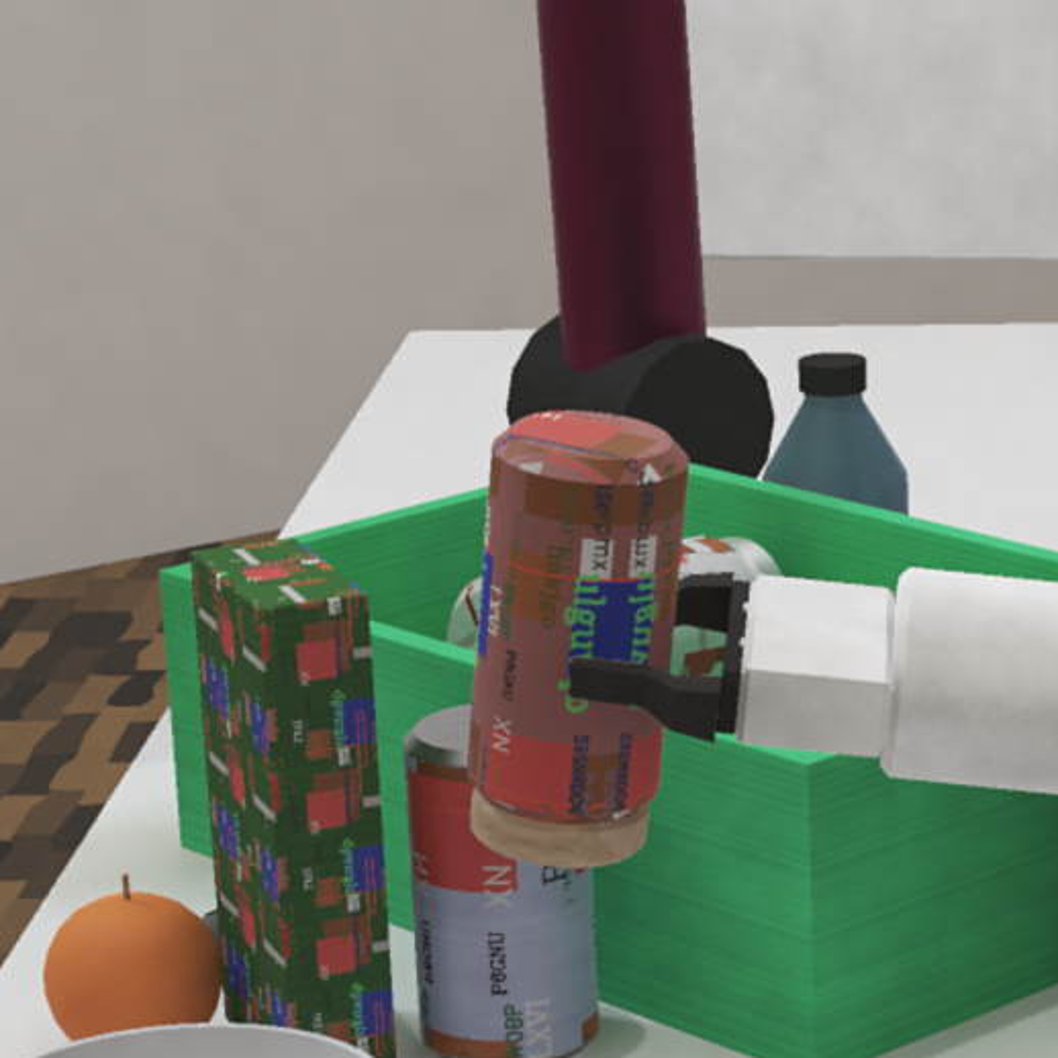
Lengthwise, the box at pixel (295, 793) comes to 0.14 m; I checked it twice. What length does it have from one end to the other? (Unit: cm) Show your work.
True size = 14.0 cm (from the question)
No estimate is needed, so the answer is 14.0 cm.
